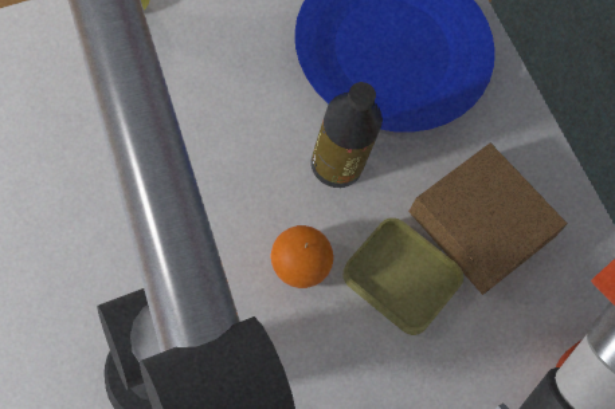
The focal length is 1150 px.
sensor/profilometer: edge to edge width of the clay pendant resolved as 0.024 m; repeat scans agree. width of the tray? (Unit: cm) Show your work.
Depth: about 137.7 cm
Edges: (362, 242), (442, 308)
Span in pixels = sqrt((442 - 362)^2 + (308 - 242)^2) = 104 px
True span = depth * span in pixels / focal length = 137.7 * 104 / 1150 = 12.5 cm
